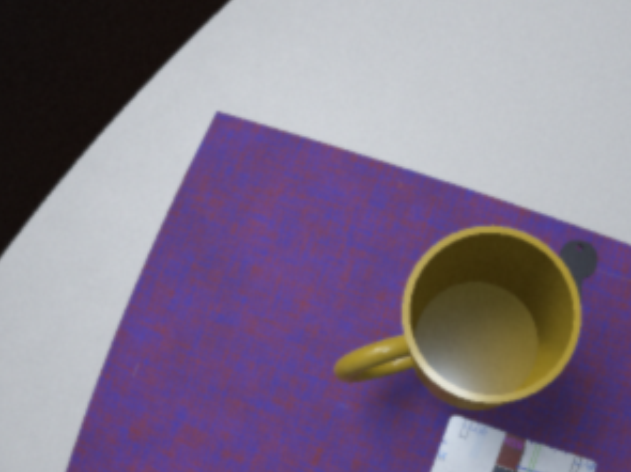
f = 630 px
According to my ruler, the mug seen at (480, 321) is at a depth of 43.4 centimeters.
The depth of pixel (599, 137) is 46.9 centimeters.
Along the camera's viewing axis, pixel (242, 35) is 55.5 centimeters out.
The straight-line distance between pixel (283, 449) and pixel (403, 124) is 26.8 centimeters.
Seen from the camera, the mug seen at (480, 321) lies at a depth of 43.4 centimeters.
